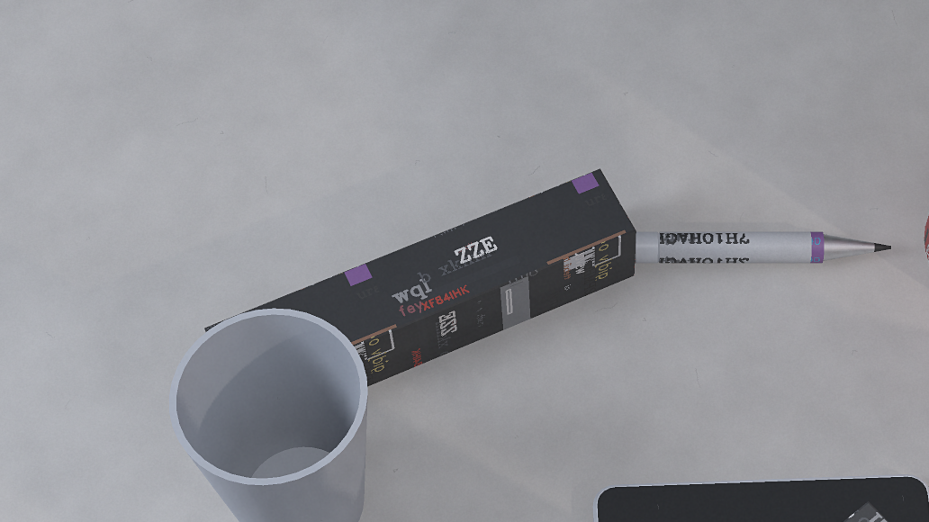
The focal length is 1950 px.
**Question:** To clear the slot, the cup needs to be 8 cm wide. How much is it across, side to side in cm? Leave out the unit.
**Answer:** 7.8

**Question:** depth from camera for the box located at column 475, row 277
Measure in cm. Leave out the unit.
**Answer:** 90.1

